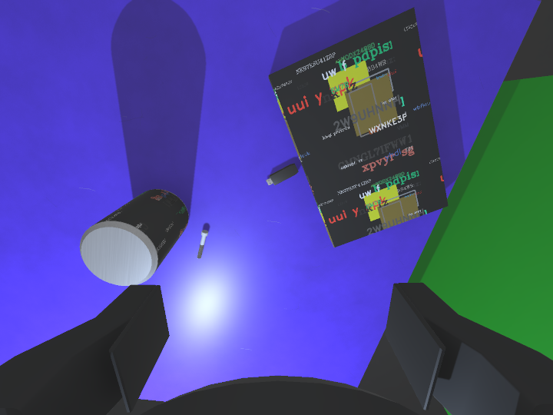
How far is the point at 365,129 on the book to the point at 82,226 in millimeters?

Approx. 395 millimetres

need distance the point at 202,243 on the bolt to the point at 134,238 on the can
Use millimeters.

Approx. 124 millimetres

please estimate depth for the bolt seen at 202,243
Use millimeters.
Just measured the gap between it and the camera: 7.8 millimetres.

7.8 millimetres can't be right. It looks like about 354 millimetres.

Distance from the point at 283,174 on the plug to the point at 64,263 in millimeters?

Approx. 349 millimetres

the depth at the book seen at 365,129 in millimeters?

Approx. 285 millimetres

